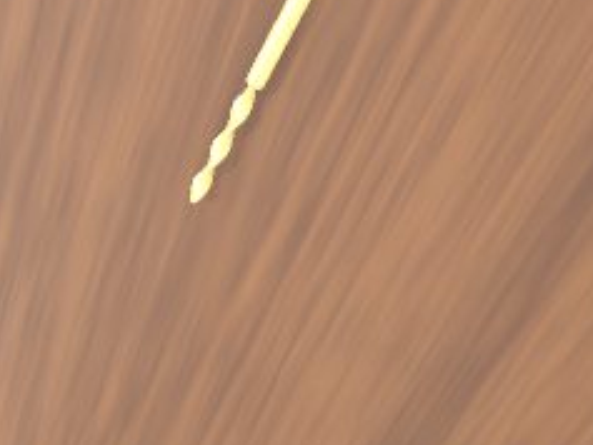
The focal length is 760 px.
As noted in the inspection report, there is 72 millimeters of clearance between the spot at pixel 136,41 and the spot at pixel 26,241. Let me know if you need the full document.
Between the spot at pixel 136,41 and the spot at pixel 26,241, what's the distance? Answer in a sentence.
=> That's given as 72 millimeters.
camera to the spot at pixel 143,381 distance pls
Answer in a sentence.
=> It's 241 millimeters away.
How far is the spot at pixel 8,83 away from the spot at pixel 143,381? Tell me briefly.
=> 100 millimeters
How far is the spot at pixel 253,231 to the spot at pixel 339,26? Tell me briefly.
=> 61 millimeters
